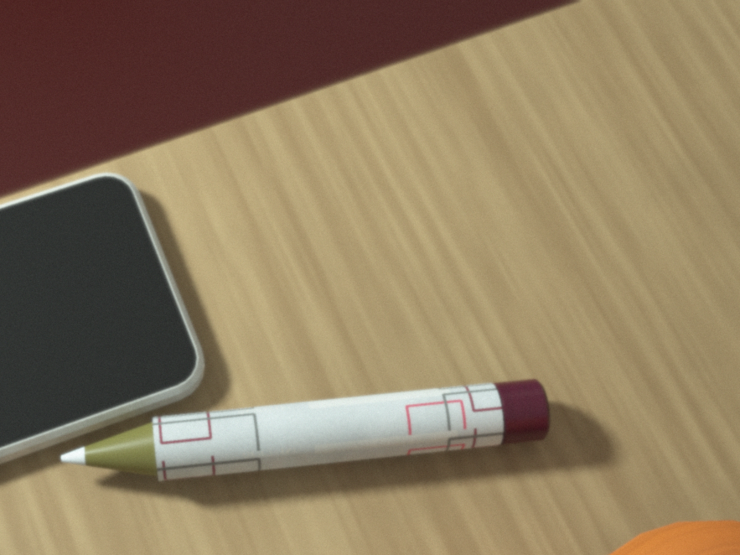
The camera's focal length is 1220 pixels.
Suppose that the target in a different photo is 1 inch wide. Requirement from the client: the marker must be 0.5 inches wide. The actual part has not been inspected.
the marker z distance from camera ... 12.8 inches
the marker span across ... 0.7 inches
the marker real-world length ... 5.2 inches
